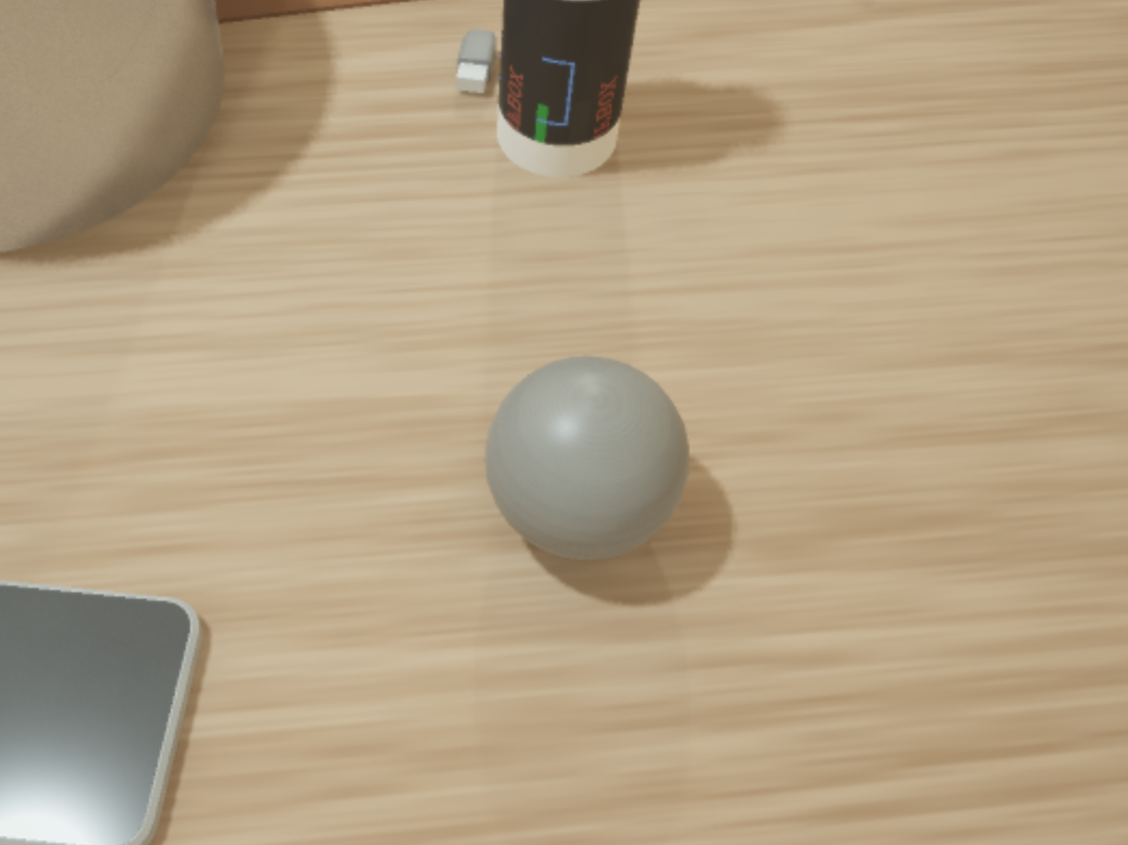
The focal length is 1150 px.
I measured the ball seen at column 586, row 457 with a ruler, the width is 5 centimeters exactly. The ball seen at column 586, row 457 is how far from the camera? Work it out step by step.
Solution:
Physical span = 5.0 cm (as stated)
Endpoints: (485, 458), (688, 458)
Apparent span = 688 − 485 = 203 px
Depth = focal length × physical span / apparent span = 1150 × 5.0 / 203 = 28.3 cm
